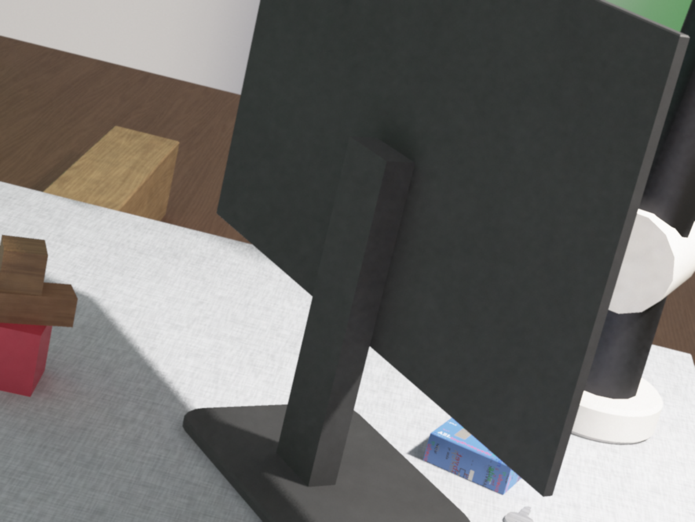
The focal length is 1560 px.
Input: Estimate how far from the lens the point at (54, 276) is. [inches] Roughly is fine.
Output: 60 inches
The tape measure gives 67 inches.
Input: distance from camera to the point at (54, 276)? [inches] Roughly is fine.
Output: 67 inches
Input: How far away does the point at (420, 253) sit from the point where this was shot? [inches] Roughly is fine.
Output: 50 inches
